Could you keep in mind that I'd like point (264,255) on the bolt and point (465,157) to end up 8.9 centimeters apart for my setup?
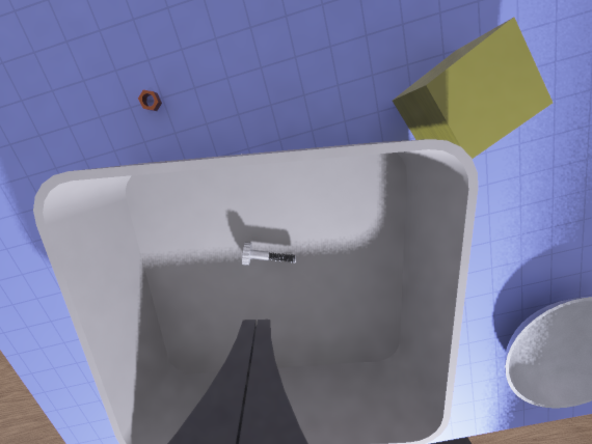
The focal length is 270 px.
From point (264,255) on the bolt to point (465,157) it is 15.1 centimeters.
